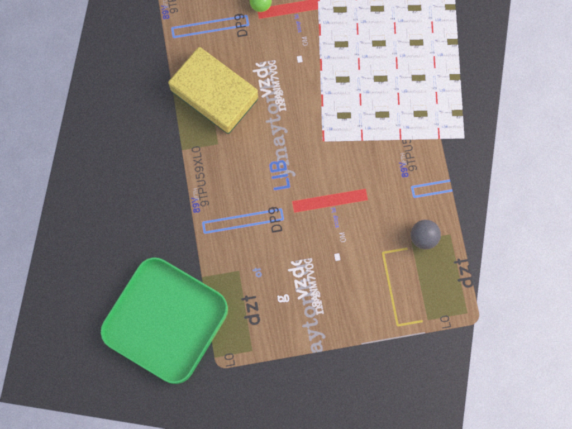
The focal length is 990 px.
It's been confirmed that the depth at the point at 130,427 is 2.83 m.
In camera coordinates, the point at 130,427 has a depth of 2.83 m.
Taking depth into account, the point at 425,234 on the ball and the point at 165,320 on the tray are 0.53 m apart.
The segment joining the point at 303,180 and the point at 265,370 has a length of 0.38 m.
